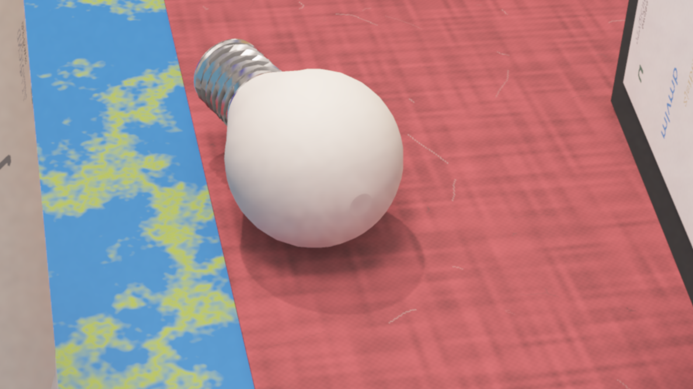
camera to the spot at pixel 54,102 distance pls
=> Approx. 20.9 inches
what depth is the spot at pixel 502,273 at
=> Approx. 18.2 inches
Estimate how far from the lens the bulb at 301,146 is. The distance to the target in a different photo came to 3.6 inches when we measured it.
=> Approx. 17 inches
